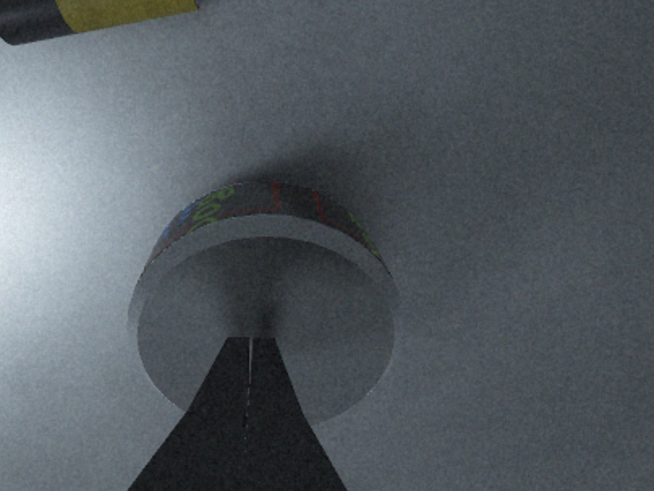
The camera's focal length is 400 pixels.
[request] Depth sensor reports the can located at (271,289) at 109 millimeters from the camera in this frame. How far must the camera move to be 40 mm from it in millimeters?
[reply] 69
